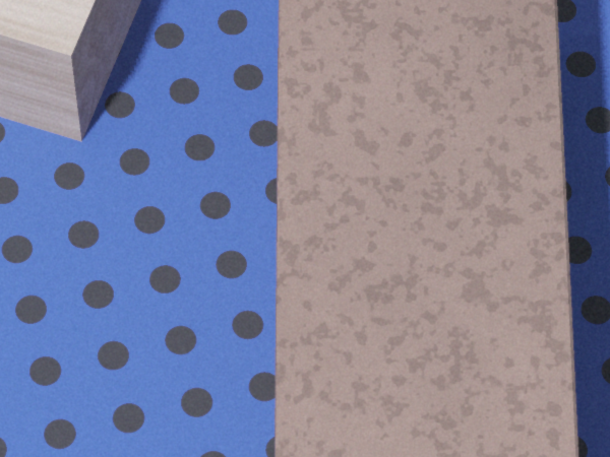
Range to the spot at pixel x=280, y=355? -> roughly 60.8 cm
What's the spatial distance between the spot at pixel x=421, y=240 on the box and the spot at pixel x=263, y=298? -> roughly 5.9 cm
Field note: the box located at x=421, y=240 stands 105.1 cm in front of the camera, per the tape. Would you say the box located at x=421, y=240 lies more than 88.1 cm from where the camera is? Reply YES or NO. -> YES
